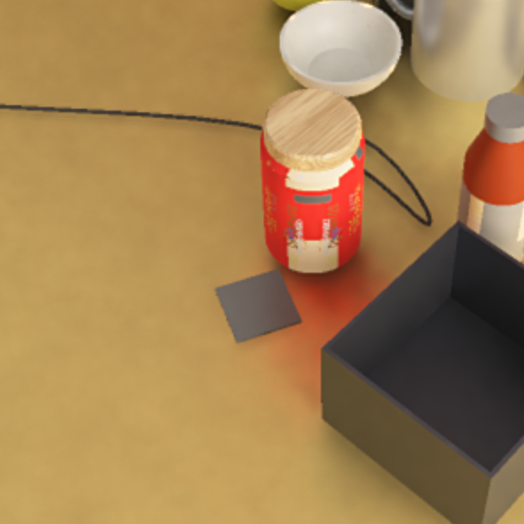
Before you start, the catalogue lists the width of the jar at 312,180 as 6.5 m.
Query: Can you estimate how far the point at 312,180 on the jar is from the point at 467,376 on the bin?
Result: Roughly 16.4 cm.
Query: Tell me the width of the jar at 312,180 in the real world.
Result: That 6.5 m doesn't fit this picture. I'd estimate 6.5 cm.
